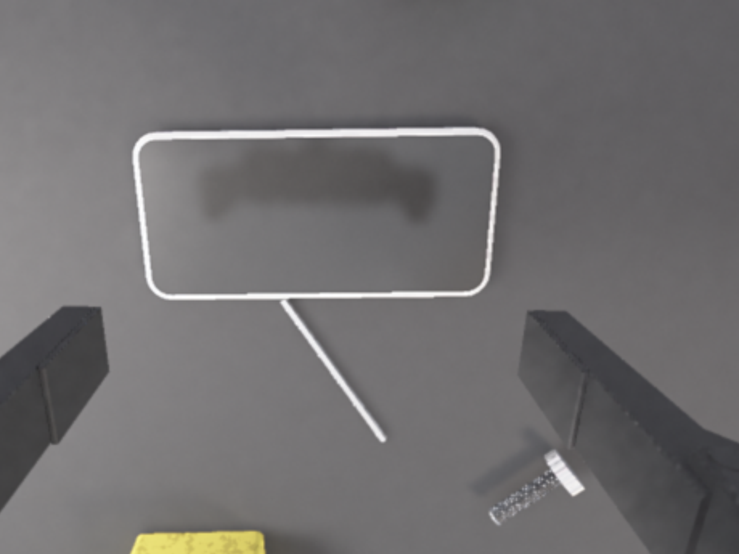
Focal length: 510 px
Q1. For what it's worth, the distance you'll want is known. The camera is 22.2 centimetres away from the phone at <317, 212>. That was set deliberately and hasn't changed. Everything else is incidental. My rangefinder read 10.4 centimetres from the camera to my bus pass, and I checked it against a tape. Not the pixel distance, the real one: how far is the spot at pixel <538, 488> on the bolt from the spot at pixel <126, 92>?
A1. It comes to 27.9 centimetres.

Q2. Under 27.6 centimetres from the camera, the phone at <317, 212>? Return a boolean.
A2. True

